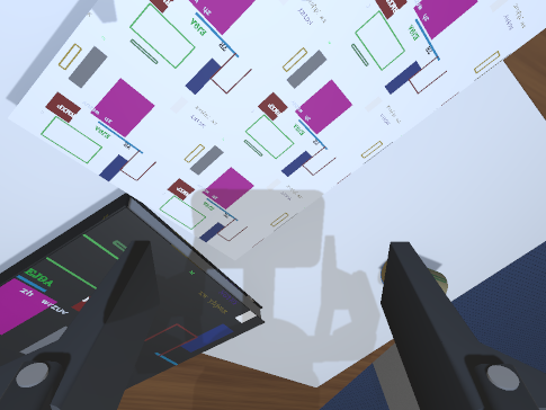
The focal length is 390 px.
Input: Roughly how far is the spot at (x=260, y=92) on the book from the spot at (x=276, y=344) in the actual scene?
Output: 258 mm
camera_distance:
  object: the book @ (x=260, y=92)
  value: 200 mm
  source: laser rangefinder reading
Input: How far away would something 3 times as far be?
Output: 600 mm
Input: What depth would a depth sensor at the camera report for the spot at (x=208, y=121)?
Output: 206 mm
